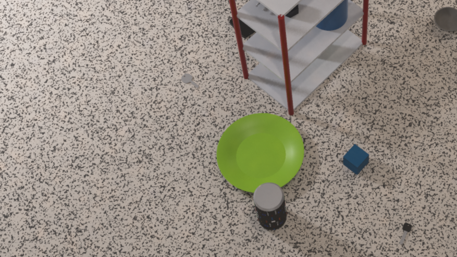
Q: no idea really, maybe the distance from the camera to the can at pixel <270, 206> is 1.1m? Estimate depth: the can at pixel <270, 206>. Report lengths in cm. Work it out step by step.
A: Real span ~ 6.4 cm
Opposite edges: (255, 208), (285, 203)
Span in the image = sqrt((285 - 255)**2 + (208 - 203)**2) = 30 px
Focal length ~ 830 px
Depth = focal length * real span / span in the image = 830 * 6.4 / 30 = 177.1 cm
